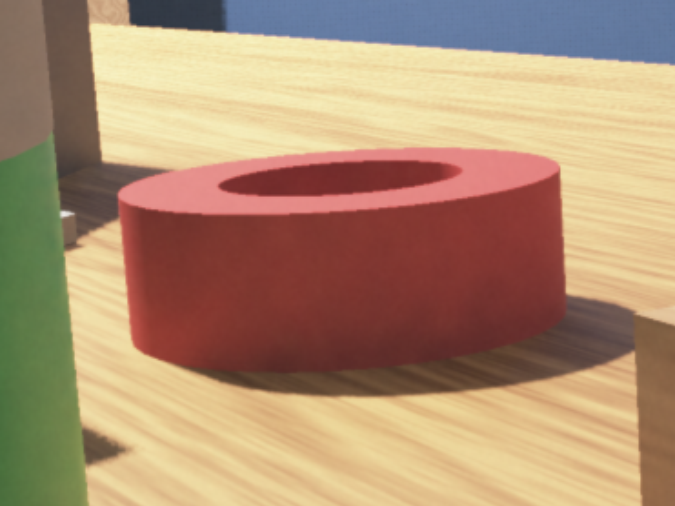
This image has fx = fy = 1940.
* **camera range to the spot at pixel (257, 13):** 2868 mm
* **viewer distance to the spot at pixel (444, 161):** 263 mm
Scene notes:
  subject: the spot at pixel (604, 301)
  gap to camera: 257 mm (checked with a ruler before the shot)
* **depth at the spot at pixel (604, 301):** 257 mm
